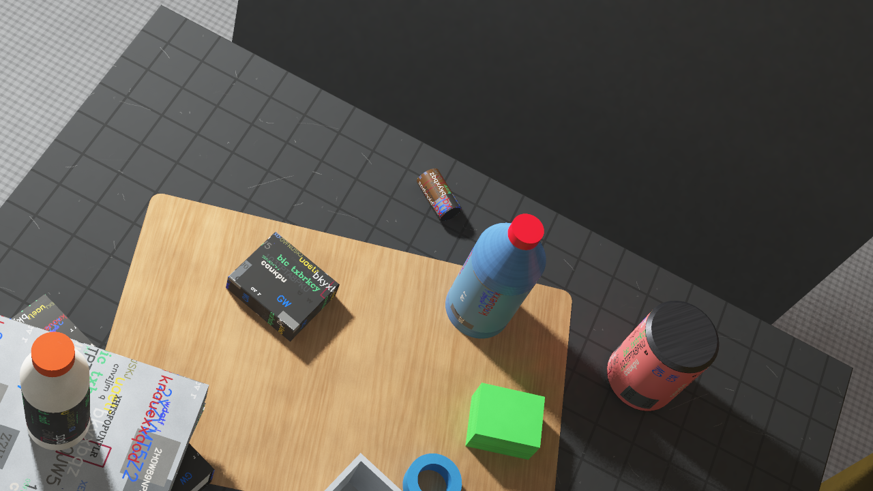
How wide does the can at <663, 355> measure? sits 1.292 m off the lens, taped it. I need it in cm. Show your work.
Distance from the camera: about 129.2 cm (your figure)
Edge pixels: (635, 328), (690, 383)
Apparent size = sqrt((690 - 635)^2 + (383 - 328)^2) = 78 px
Focal length: about 1230 px
Real size = distance from the camera * apparent size / focal length = 129.2 * 78 / 1230 = 8.2 cm
